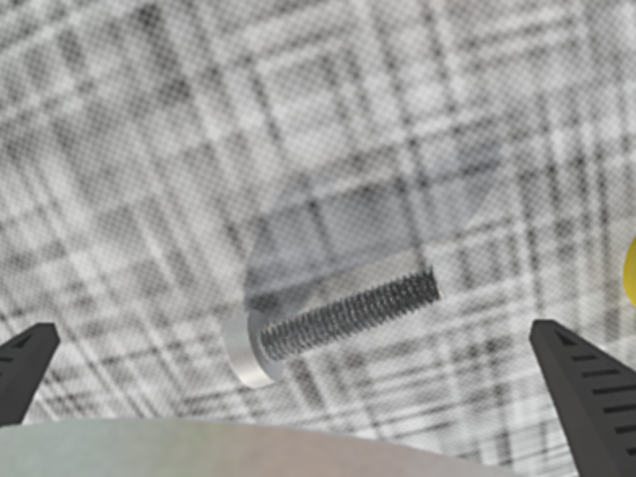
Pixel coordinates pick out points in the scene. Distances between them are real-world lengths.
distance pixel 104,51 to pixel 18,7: 2.5 centimeters
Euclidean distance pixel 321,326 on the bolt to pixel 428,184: 4.1 centimeters
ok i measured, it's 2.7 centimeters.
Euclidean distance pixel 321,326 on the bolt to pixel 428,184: 2.7 centimeters
